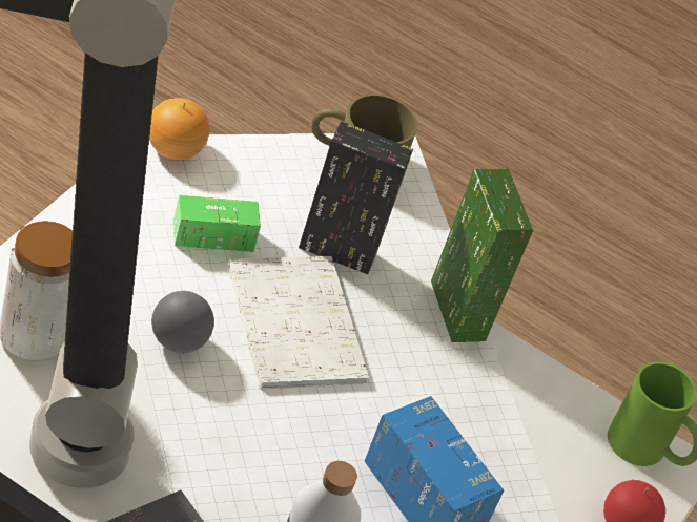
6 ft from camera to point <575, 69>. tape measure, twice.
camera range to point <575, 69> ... 6 ft
